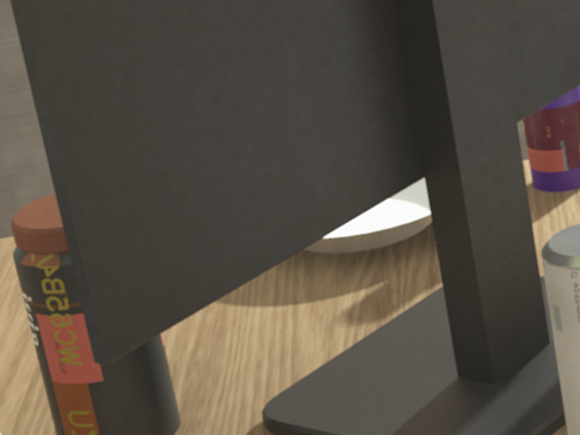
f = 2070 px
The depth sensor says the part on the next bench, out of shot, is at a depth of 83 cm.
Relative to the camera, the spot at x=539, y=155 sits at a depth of 142 cm.
